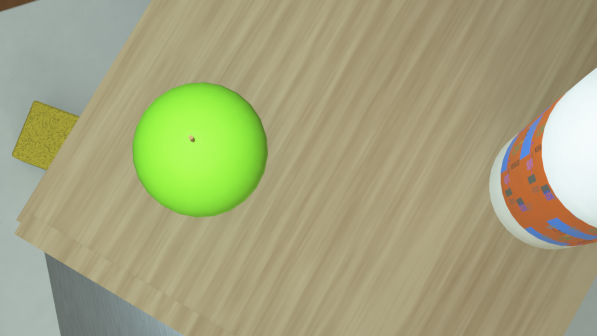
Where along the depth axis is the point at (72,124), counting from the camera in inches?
About 42.3 in.
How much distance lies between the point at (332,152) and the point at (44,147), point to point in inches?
About 20.6 in.
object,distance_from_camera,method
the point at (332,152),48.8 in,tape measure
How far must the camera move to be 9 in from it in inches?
39.8 in.
